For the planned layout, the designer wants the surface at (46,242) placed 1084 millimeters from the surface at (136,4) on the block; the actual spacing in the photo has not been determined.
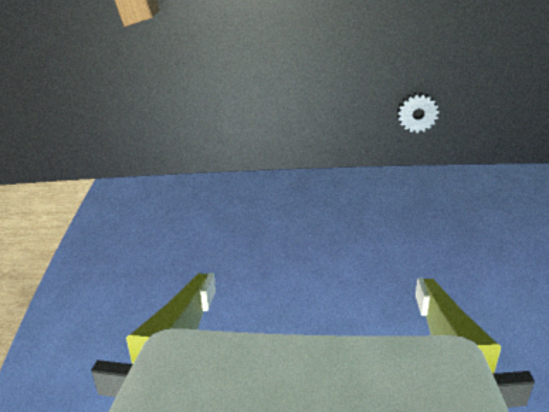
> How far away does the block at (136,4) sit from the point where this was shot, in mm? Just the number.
376
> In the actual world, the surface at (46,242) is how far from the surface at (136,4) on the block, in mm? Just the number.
1301
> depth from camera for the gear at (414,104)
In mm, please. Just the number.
445
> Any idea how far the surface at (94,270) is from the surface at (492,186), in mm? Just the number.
858
